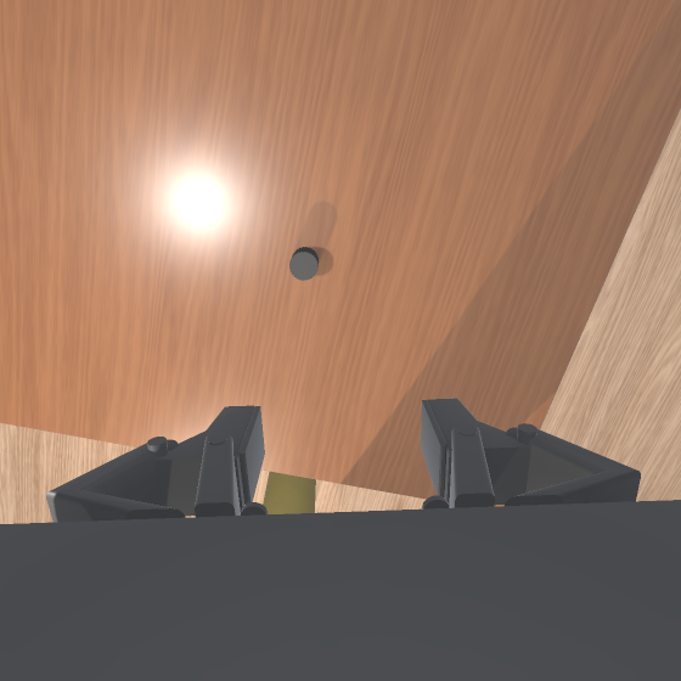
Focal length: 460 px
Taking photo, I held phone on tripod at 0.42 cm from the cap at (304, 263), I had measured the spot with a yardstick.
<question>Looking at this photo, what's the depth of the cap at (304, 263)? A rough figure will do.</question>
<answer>I think there's been a mix-up: it looks like 0.42 metres, not 0.42 cm.</answer>
